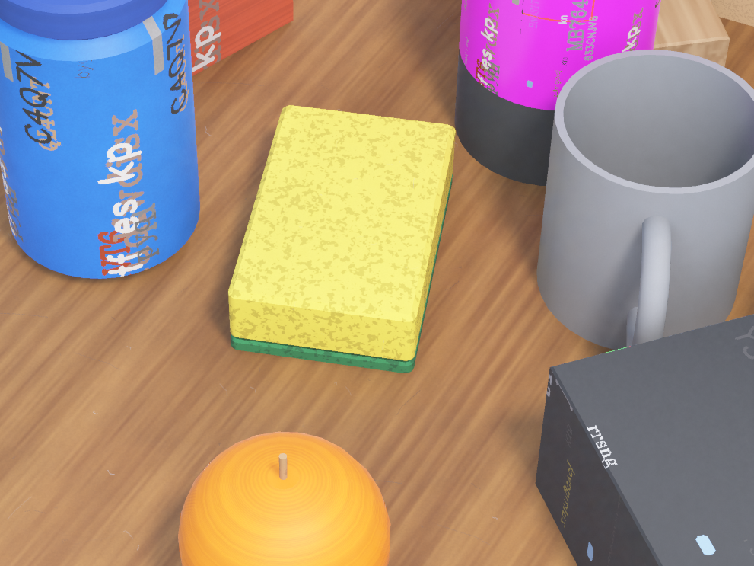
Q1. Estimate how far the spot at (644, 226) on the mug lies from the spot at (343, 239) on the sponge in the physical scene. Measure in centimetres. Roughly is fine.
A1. Approx. 11 cm

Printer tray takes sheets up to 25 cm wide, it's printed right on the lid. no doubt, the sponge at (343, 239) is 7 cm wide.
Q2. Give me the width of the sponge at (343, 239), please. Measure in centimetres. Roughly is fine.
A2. 7 cm

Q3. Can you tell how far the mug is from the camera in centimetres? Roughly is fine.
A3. Approx. 70 cm

